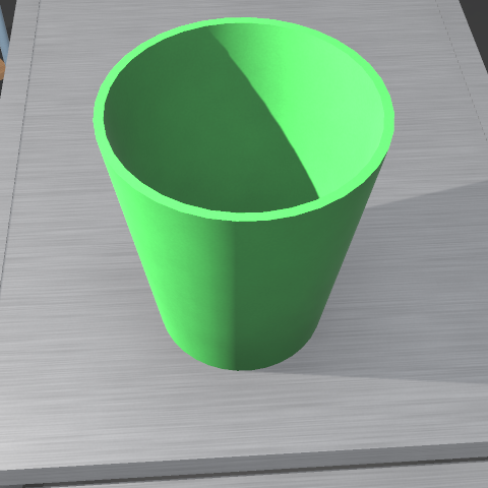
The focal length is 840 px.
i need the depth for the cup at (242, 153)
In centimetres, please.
Approx. 31 centimeters
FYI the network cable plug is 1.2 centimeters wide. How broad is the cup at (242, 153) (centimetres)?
Approx. 8 centimeters
